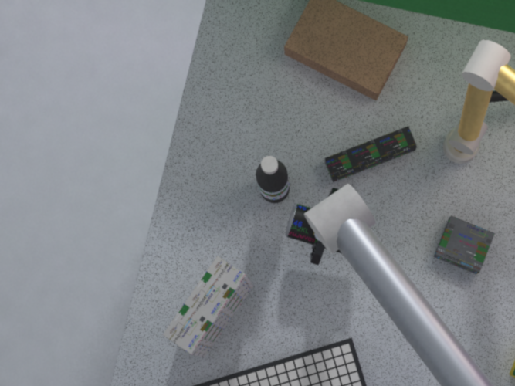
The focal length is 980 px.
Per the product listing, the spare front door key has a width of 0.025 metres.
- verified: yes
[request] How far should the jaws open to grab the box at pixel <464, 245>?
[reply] Measured across, the box at pixel <464, 245> comes to 0.09 metres.
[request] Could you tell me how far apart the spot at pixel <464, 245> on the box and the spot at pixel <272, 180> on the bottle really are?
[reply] Straight-line distance, the spot at pixel <464, 245> on the box to the spot at pixel <272, 180> on the bottle: 0.41 metres.
